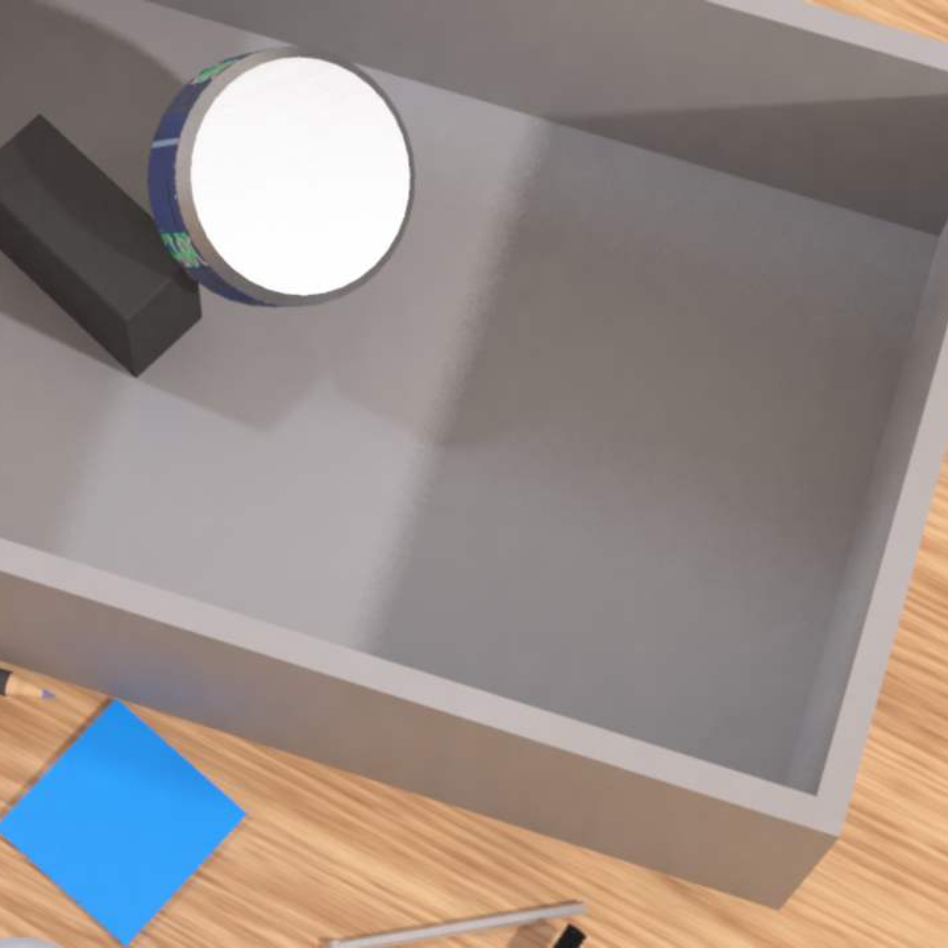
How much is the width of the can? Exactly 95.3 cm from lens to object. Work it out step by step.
Distance from the camera = 95.3 cm (your figure)
Endpoints: (148, 176), (414, 176)
Size in pixels = 414 - 148 = 266 px
Focal length ≈ 2900 px
Actual size = distance from the camera * size in pixels / focal length = 95.3 * 266 / 2900 = 8.7 cm
